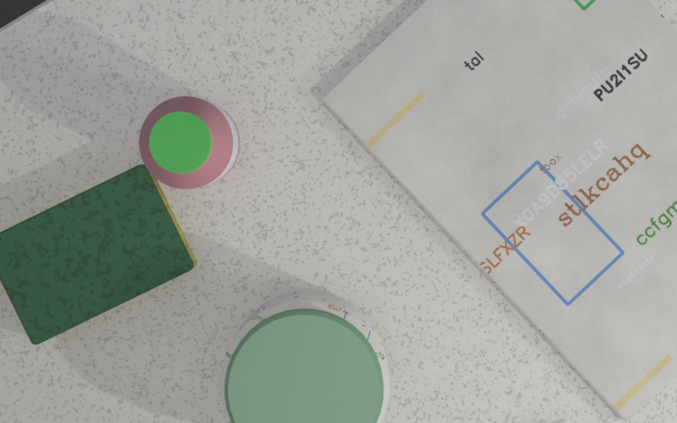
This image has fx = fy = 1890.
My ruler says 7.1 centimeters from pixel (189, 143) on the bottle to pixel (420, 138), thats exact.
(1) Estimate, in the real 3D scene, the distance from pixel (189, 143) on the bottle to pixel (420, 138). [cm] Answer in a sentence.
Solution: The vector from pixel (189, 143) on the bottle to pixel (420, 138) has a length of 7.1 centimetres.
